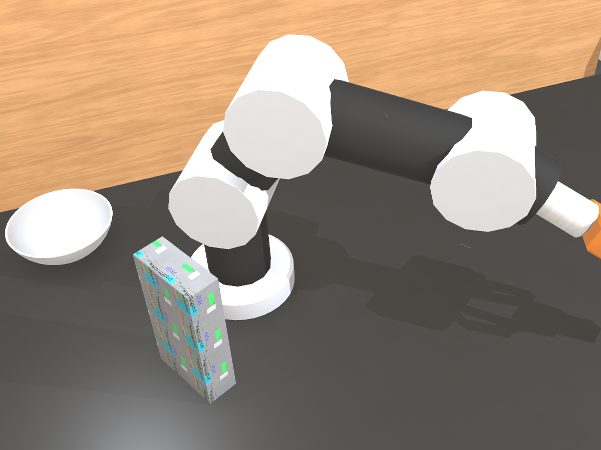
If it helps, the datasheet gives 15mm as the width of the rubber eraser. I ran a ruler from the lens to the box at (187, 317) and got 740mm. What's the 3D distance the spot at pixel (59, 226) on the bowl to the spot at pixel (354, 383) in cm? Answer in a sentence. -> A straight line from the spot at pixel (59, 226) on the bowl to the spot at pixel (354, 383) would be 51.1 centimetres long.
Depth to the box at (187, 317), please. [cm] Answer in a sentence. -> The box at (187, 317) is at a depth of 74 centimetres.
